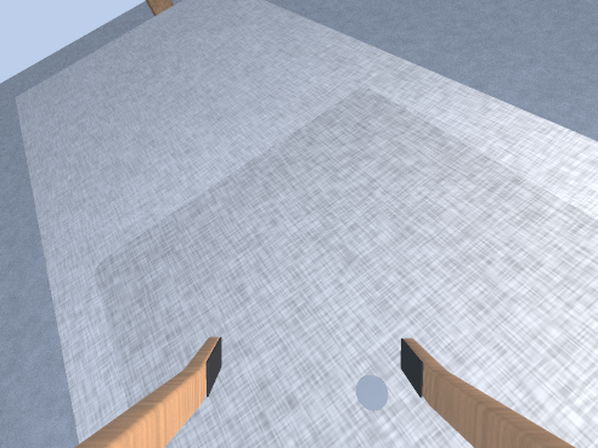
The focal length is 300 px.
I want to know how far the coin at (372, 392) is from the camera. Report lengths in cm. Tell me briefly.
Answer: Roughly 23 cm.
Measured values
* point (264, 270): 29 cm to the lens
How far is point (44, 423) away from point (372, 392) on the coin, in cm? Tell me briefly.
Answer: I get 156 cm.
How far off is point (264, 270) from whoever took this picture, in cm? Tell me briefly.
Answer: Depth: 29 cm.
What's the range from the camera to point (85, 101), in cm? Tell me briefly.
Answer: 55 cm.
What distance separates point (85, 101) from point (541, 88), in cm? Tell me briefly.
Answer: I get 186 cm.
